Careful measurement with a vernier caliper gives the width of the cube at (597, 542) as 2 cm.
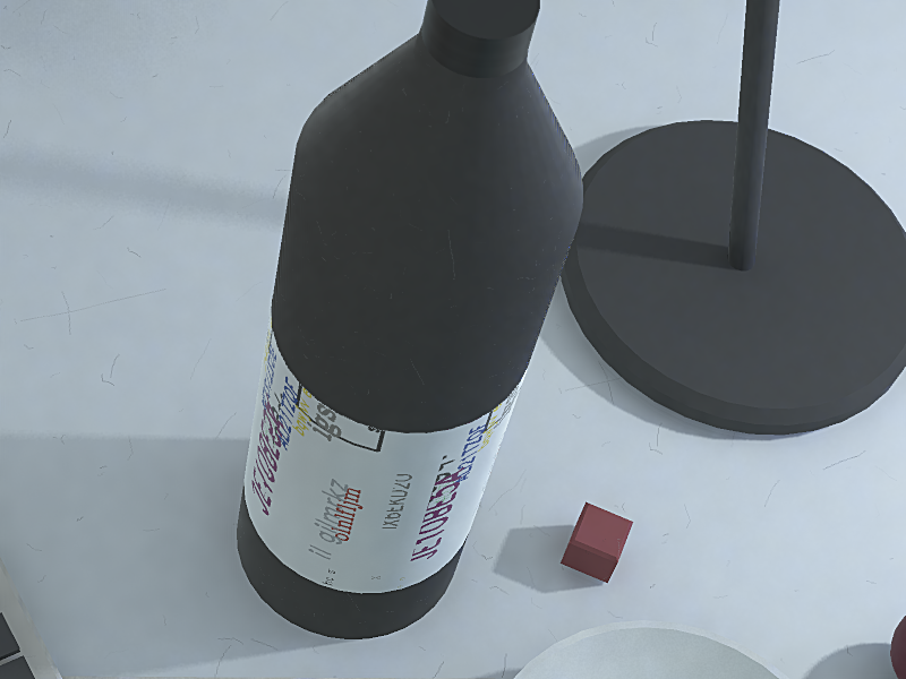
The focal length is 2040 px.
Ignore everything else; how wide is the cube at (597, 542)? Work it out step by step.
Actual span ≈ 2.0 cm (from the question)
Answer: 2.0 cm
